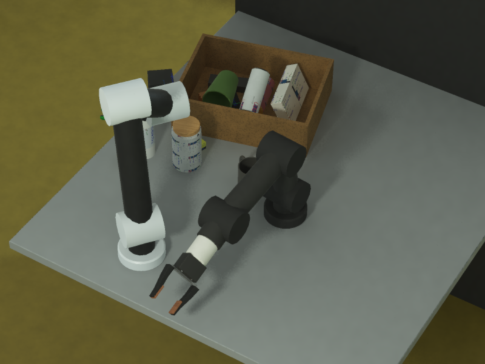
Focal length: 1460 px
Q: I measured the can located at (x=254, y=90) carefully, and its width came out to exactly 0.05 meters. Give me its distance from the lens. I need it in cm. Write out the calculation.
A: Physical span ≈ 5.0 cm (as stated)
Opposite edges: (246, 87), (264, 93)
Span in the image = sqrt((264 - 246)^2 + (93 - 87)^2) = 19 px
Depth = focal length * physical span / span in the image = 1460 * 5.0 / 19 = 384.2 cm
